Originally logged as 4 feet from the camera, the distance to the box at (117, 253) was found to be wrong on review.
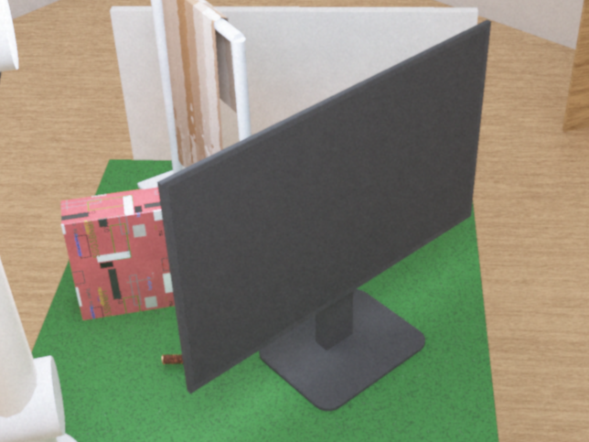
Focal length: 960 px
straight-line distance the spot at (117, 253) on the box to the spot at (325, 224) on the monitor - 1.2 feet
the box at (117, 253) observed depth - 4.9 feet
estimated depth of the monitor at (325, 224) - 4.3 feet
